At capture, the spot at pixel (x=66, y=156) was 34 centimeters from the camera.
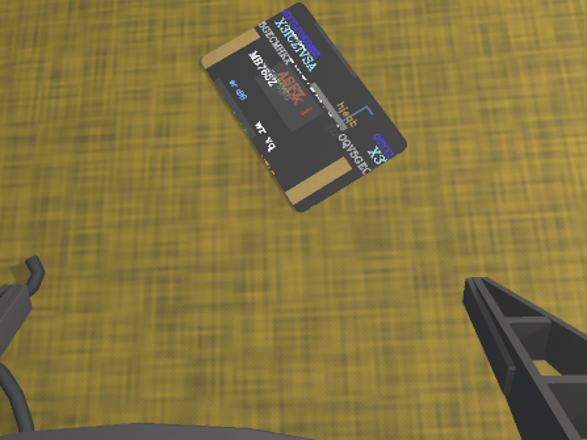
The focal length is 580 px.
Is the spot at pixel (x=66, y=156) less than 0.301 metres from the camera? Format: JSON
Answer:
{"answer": false}
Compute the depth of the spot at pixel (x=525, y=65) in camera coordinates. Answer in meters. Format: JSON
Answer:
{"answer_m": 0.331}
